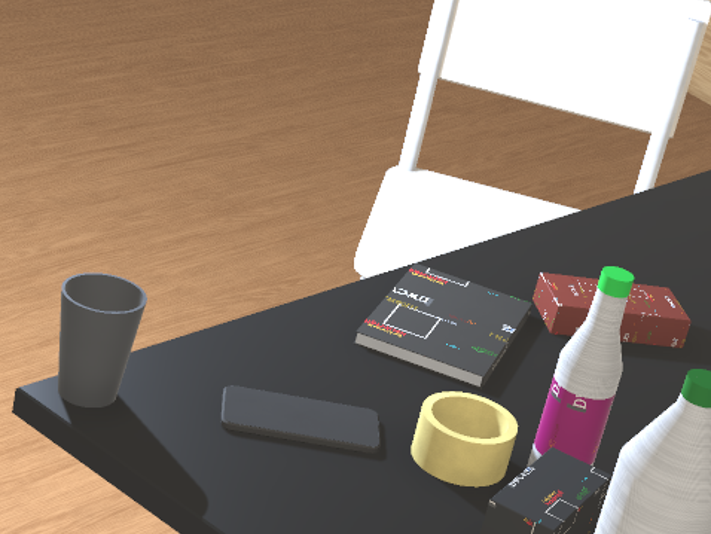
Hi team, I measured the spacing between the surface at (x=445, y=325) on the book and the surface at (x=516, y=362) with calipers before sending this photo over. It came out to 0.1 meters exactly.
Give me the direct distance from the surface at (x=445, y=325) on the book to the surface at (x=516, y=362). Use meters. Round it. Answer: 0.1
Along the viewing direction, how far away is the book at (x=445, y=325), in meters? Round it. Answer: 2.3
